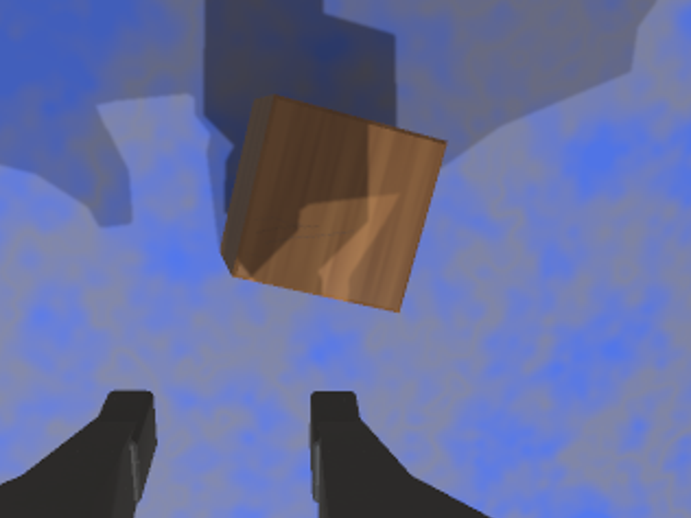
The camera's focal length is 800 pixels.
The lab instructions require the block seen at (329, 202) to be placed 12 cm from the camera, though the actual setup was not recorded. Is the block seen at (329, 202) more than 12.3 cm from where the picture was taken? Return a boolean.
True
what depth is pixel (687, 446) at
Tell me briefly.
23.7 cm, roughly.
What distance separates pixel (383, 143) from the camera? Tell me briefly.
Somewhere near 16.4 cm.
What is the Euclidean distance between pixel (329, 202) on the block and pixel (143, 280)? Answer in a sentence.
That's roughly 5.8 cm.
